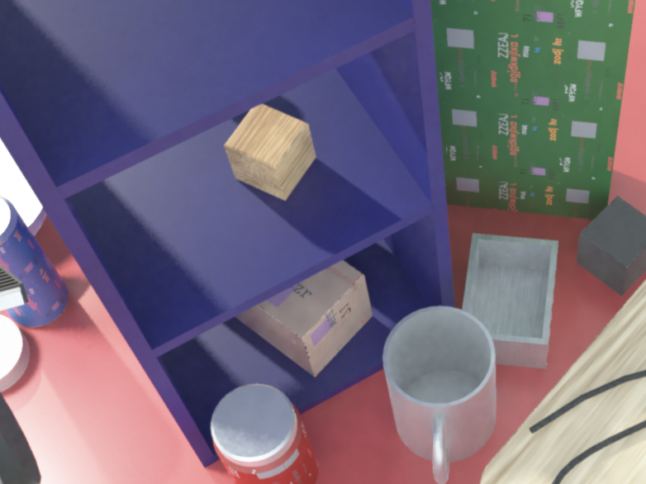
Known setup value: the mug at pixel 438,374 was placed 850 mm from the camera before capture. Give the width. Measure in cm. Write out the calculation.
Depth ≈ 85.0 cm, as given
Opposite edges: (391, 404), (495, 383)
Apparent size = sqrt((495 - 391)^2 + (404 - 383)^2) = 106 px
Focal length ≈ 1220 px
Physical size = depth * apparent size / focal length = 85.0 * 106 / 1220 = 7.4 cm
